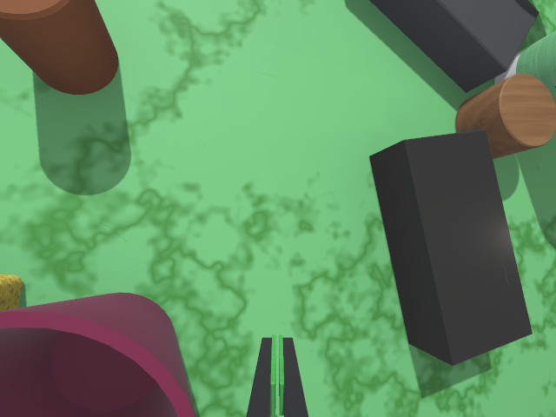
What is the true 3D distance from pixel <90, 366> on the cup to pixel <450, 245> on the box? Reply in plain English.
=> The distance is about 17.7 centimeters.
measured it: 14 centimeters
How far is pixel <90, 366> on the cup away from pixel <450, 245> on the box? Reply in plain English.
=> According to the information above, 14 centimeters.
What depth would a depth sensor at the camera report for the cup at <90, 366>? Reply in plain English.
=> The camera is 10.3 centimeters from the cup at <90, 366>.
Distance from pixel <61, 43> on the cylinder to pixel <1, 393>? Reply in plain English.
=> Straight line: 9.7 centimeters.
